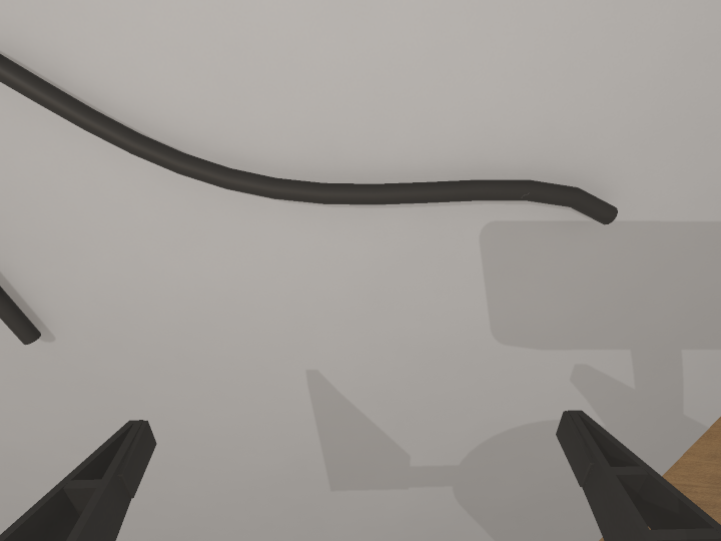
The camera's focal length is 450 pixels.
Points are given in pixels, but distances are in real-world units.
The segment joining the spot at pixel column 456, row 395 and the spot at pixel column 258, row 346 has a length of 9 centimetres.
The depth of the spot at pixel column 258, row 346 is 19 centimetres.
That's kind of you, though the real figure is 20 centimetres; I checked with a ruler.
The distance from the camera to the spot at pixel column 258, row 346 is 20 centimetres.
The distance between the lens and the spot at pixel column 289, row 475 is 26 centimetres.
